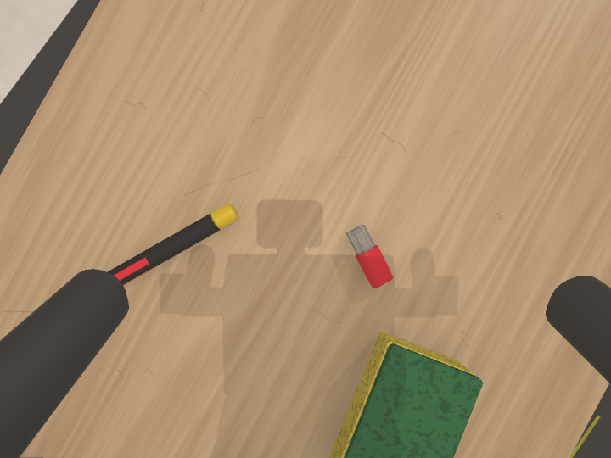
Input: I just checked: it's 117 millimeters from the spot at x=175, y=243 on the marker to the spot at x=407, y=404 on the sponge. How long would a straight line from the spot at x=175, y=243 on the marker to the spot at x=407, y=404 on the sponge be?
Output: 117 millimeters
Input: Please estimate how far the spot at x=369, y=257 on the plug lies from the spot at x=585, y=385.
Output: 125 millimeters
